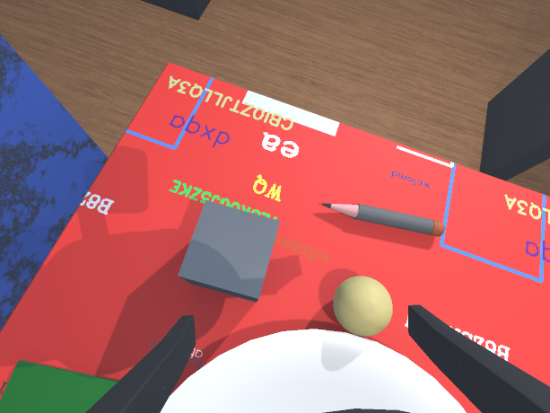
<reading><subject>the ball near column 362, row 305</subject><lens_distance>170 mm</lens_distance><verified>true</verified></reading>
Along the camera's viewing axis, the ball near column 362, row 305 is 170 mm out.
